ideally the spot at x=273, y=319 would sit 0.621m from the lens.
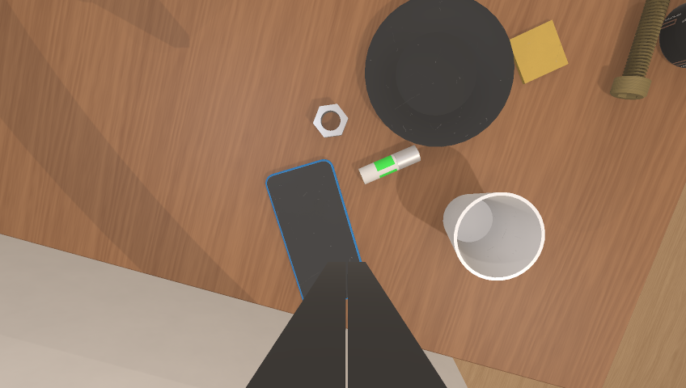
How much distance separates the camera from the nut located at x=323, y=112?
about 0.374m
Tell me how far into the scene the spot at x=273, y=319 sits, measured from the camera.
about 0.805m
